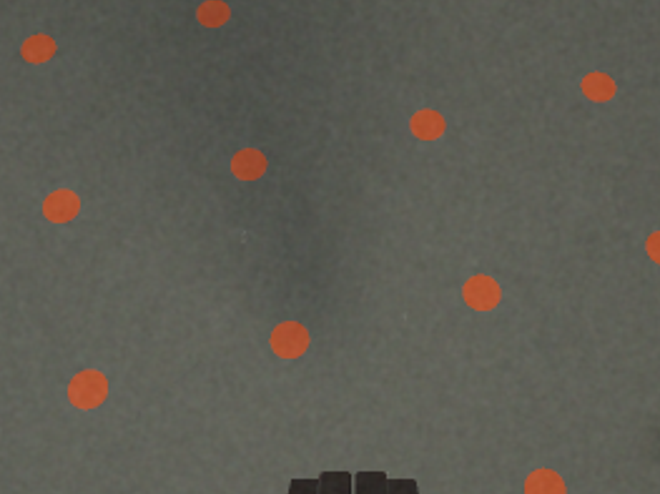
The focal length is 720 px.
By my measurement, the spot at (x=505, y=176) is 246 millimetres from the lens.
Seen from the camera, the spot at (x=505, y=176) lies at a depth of 246 millimetres.
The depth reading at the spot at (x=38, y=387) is 224 millimetres.
